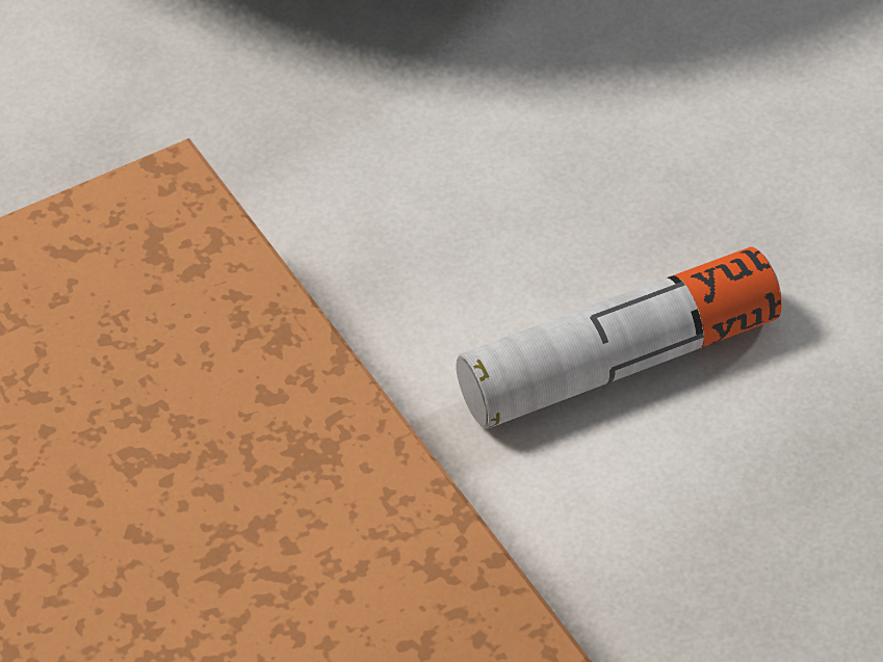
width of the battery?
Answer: Approx. 1 cm.
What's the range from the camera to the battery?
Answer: Approx. 39.9 cm.
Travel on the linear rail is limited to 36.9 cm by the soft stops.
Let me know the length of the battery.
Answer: Approx. 4.5 cm.
